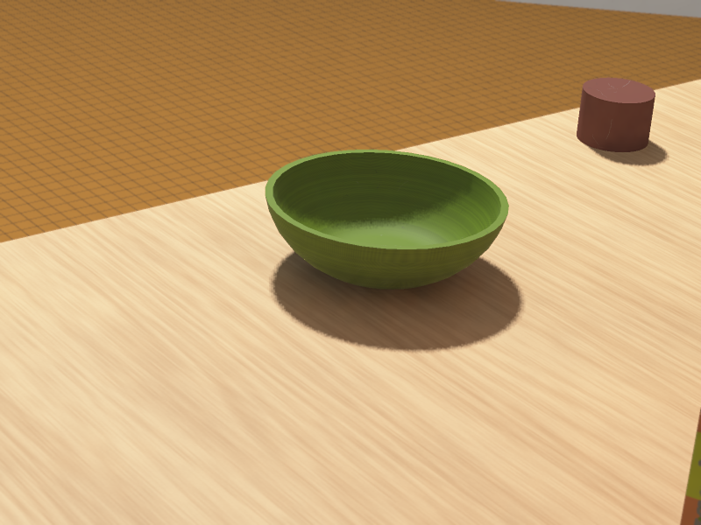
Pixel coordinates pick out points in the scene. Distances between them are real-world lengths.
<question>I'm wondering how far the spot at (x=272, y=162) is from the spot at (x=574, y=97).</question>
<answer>64.6 cm</answer>
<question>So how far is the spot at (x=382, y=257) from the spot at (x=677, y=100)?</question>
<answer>30.1 cm</answer>
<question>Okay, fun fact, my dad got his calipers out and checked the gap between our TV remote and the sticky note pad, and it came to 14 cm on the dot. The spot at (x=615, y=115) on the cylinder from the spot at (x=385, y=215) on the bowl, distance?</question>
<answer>15 cm</answer>
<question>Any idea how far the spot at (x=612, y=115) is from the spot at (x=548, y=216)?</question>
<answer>8.8 cm</answer>
